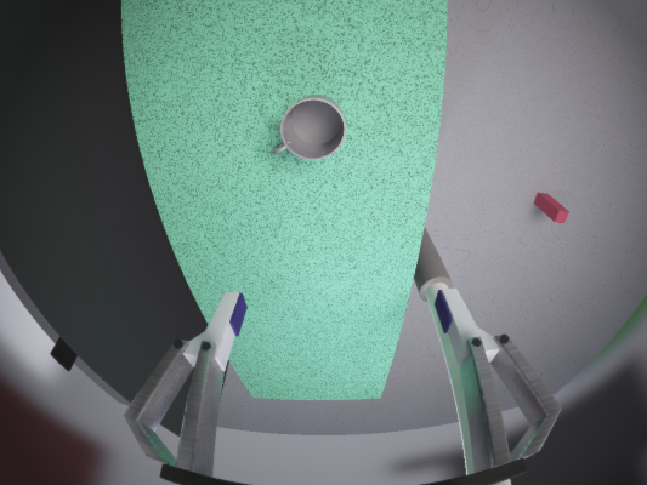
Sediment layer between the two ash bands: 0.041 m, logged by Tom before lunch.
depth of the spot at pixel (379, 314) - 0.698 m.
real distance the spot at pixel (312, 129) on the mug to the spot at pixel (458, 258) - 1.374 m.
